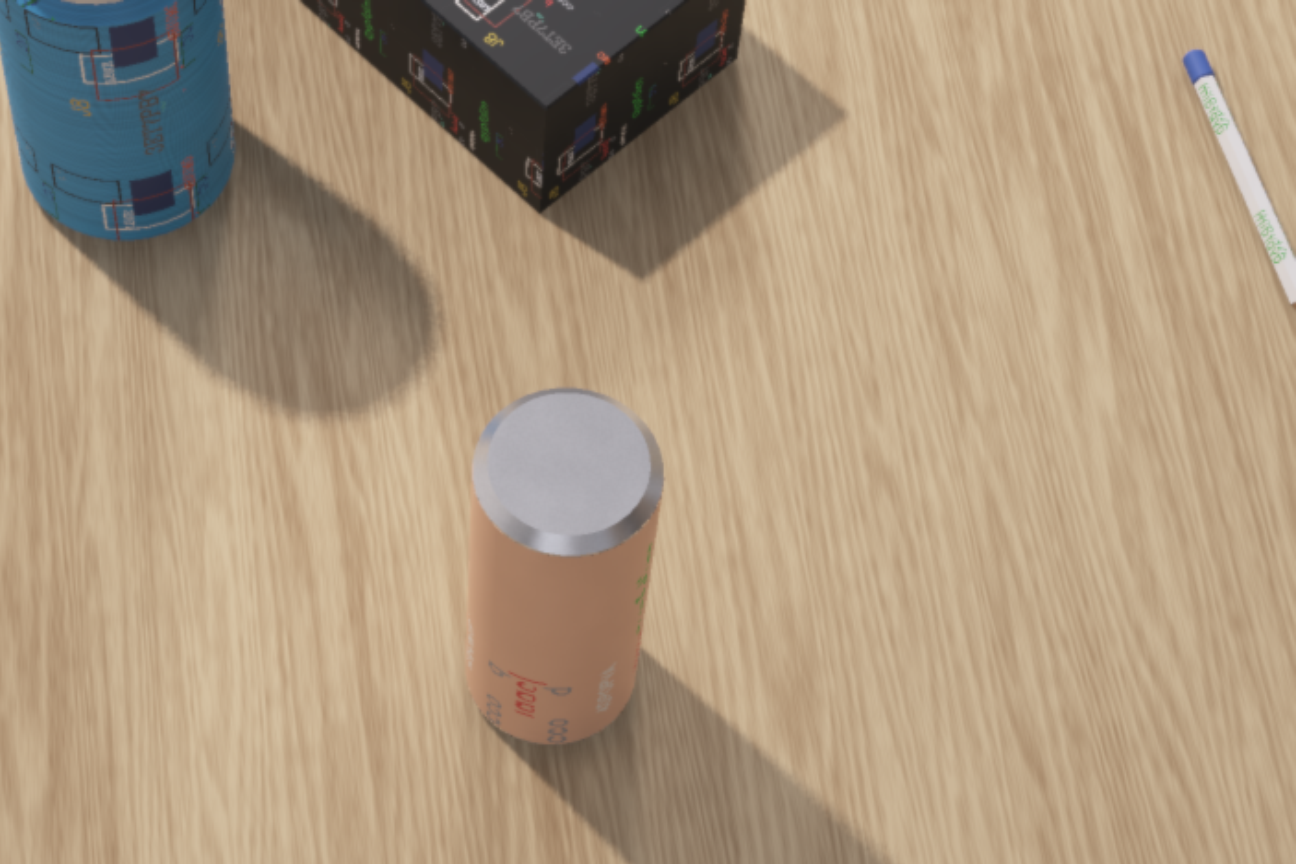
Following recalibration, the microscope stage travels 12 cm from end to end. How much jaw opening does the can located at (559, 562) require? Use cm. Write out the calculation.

Depth ≈ 90.9 cm
Opposite edges: (468, 563), (649, 569)
Size in pixels = √((649 - 468)² + (569 - 563)²) = 181 px
Focal length ≈ 3220 px
Physical size = depth × size in pixels / focal length = 90.9 × 181 / 3220 = 5.1 cm
